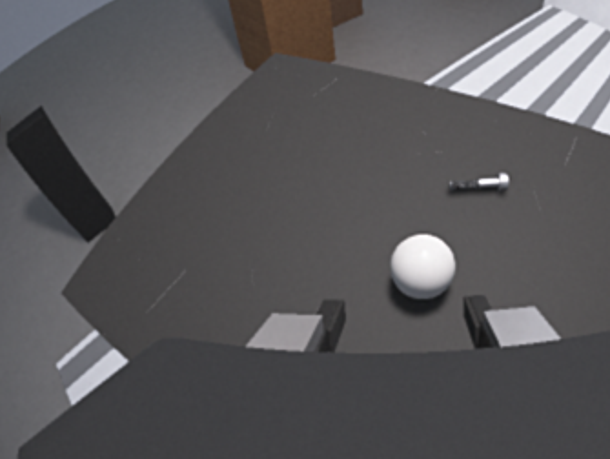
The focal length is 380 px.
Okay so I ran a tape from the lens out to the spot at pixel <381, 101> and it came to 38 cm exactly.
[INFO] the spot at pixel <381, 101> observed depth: 38 cm
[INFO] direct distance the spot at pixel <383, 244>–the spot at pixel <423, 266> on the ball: 6.3 cm
